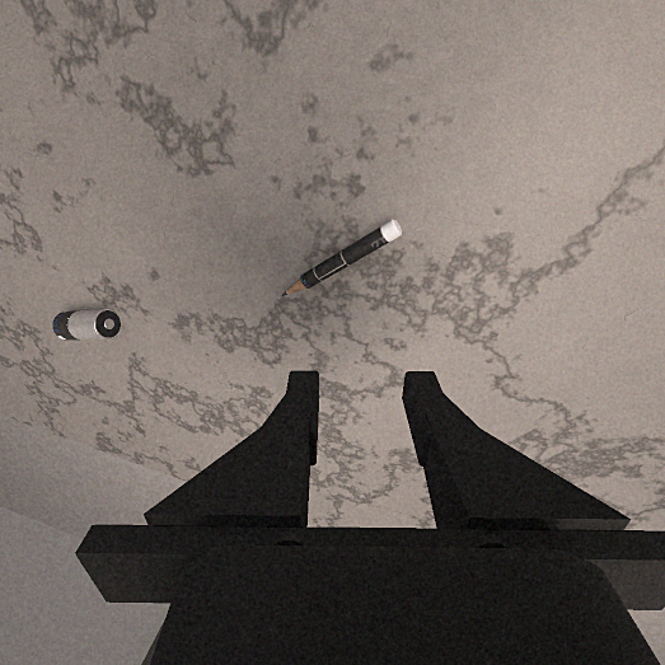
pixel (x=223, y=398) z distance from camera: 33.8cm
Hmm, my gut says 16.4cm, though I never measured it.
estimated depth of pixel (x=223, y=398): 33.8cm
